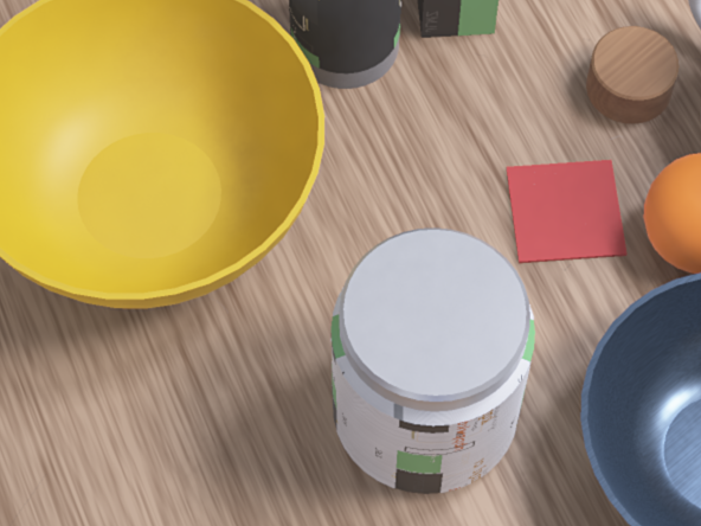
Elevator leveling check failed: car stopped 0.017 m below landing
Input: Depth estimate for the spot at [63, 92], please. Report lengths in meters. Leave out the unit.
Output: 0.94
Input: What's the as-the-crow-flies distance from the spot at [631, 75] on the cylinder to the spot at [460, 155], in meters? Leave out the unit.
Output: 0.097
